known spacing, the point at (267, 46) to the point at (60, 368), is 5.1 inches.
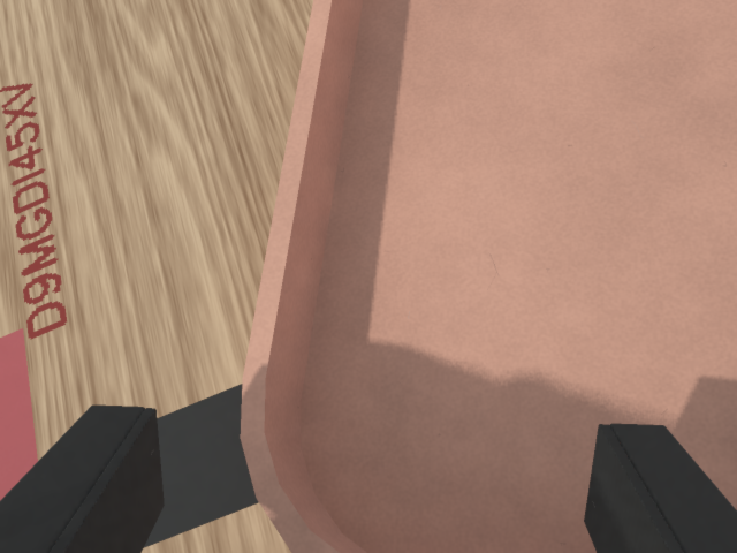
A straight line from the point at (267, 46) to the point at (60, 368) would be 5.1 inches long.
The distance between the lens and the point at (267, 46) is 9.6 inches.
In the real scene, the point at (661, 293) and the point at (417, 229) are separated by 2.7 inches, point to point.
